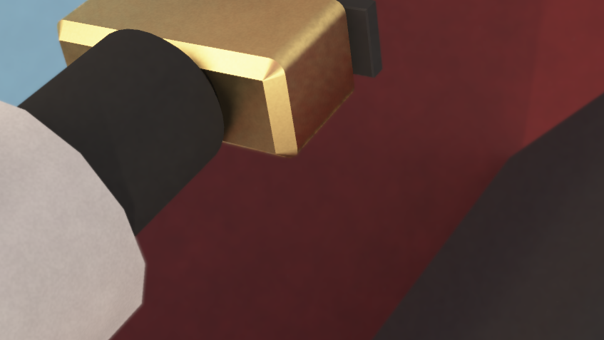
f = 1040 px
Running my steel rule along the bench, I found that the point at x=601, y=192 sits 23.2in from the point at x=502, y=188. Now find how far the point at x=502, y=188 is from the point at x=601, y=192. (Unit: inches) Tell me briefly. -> I get 23.2in.
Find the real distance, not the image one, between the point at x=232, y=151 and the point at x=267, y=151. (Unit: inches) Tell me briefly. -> It comes to 51.2in.
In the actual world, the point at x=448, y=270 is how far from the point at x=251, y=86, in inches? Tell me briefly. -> It comes to 41.9in.
